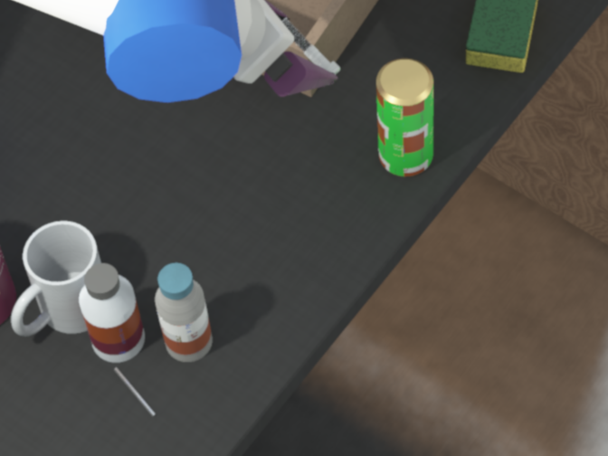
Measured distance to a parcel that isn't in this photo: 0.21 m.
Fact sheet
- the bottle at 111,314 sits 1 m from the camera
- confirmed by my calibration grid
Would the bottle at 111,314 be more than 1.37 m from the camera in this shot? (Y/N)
N
